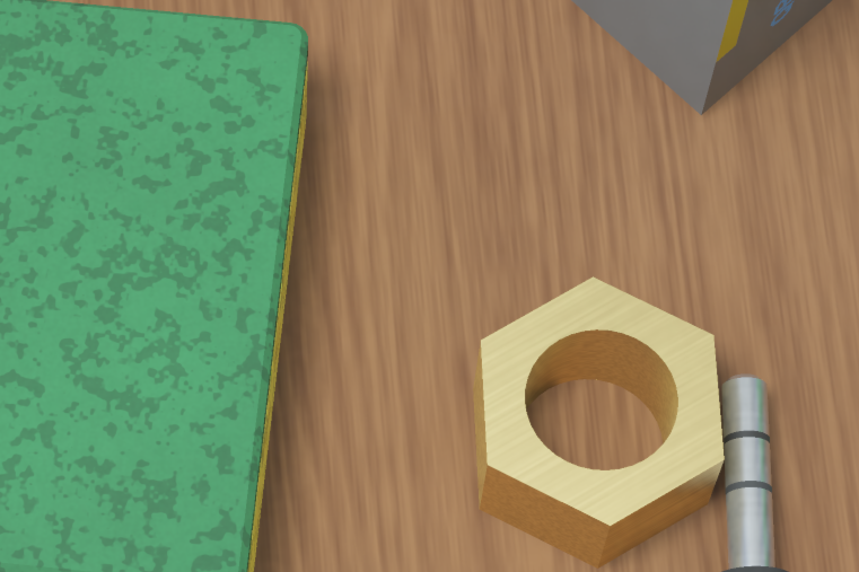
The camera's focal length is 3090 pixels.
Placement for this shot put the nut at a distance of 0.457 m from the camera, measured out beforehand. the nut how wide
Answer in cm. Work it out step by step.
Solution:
Distance ~ 45.7 cm (your figure)
Edge pixels: (475, 429), (719, 416)
Size in pixels = sqrt((719 - 475)**2 + (429 - 416)**2) = 244 px
True size = distance * size in pixels / focal length = 45.7 * 244 / 3090 = 3.6 cm
